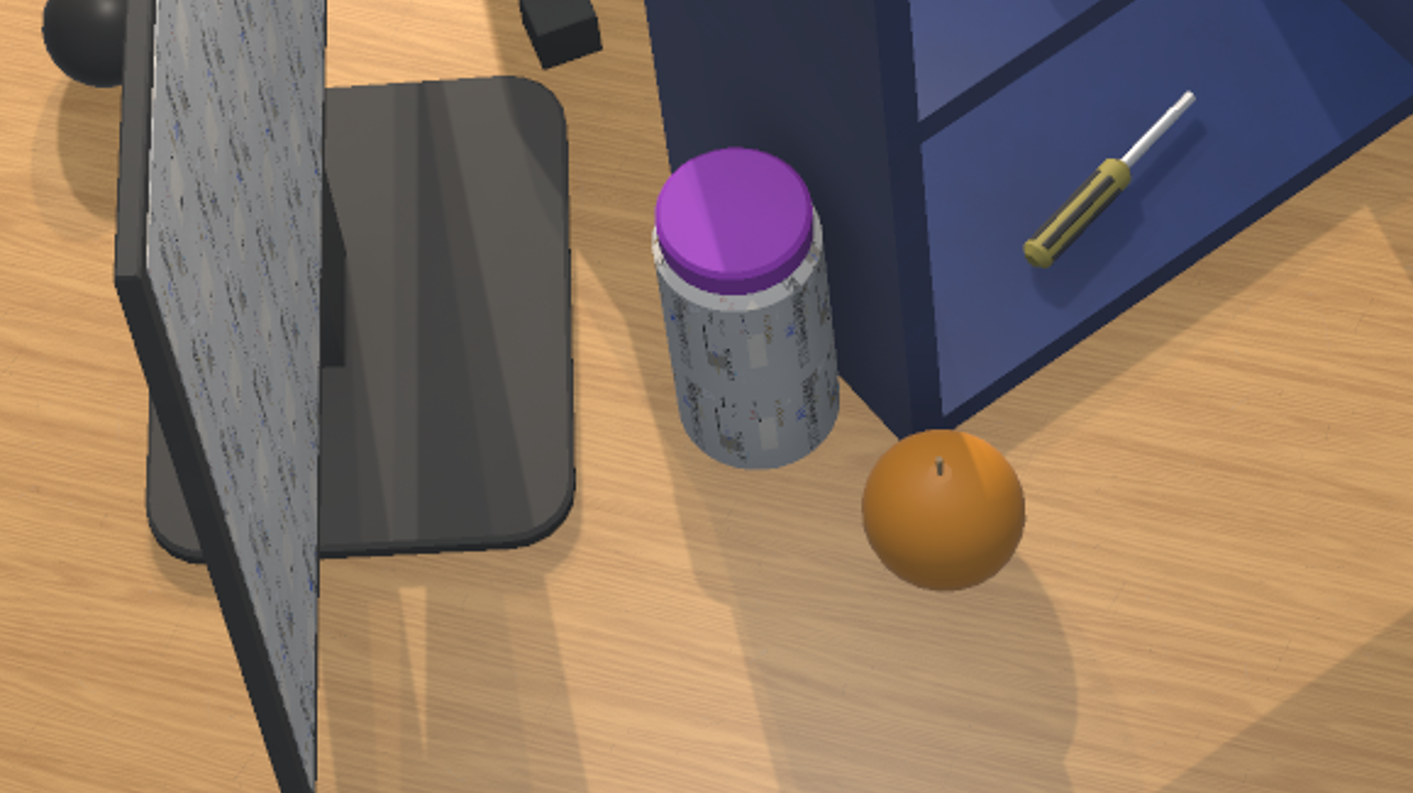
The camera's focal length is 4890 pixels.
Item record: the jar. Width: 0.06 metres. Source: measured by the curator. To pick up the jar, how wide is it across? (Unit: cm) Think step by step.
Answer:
Actual size: about 6.0 cm (as stated)
Answer: 6.0 cm
